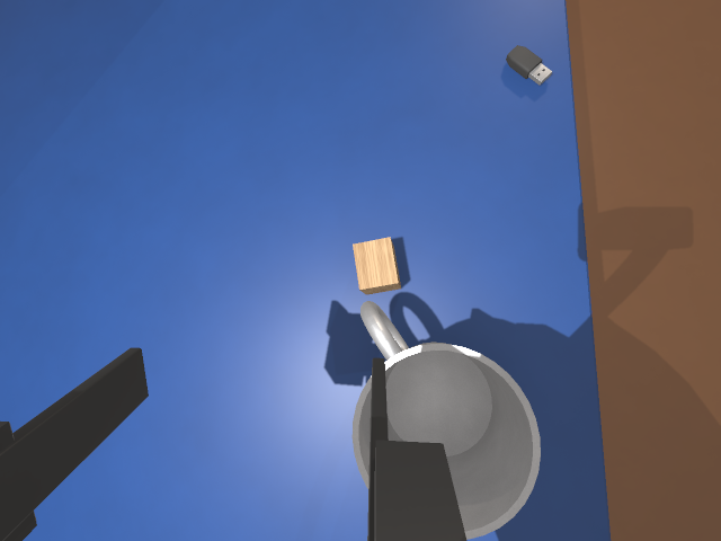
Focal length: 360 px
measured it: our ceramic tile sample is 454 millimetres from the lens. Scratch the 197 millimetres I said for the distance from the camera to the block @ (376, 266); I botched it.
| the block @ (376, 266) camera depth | 259 millimetres |
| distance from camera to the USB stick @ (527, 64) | 287 millimetres |
